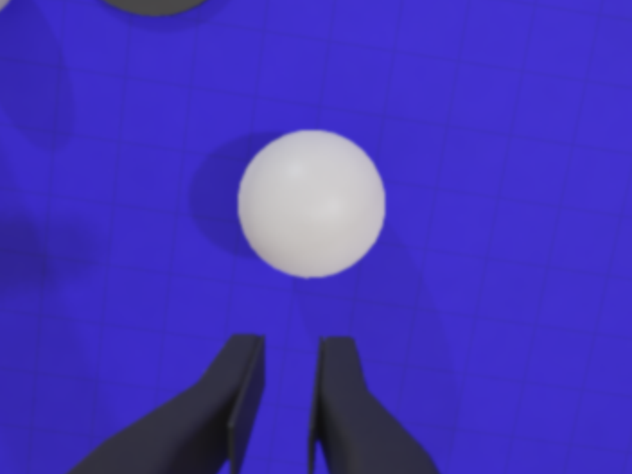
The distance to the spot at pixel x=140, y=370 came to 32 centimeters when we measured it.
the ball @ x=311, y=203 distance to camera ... 22.3 centimeters
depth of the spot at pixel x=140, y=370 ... 32 centimeters
